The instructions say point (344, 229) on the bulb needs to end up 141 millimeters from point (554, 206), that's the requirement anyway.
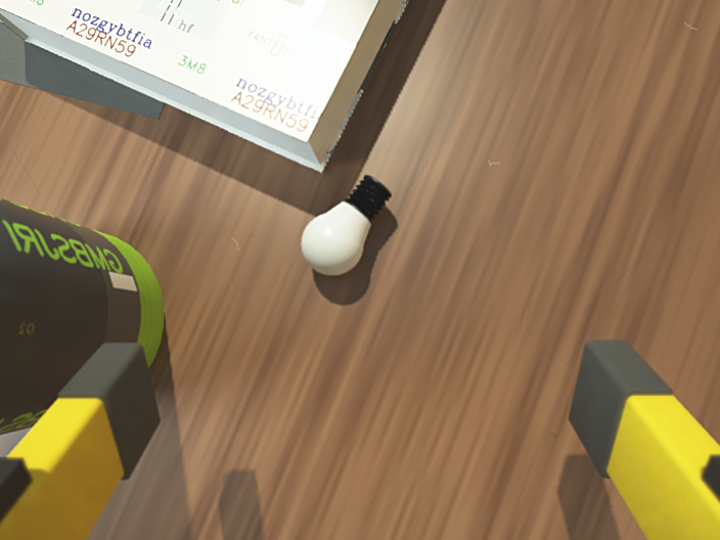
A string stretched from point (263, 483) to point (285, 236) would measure 84 millimeters.
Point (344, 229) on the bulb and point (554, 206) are 73 millimeters apart.
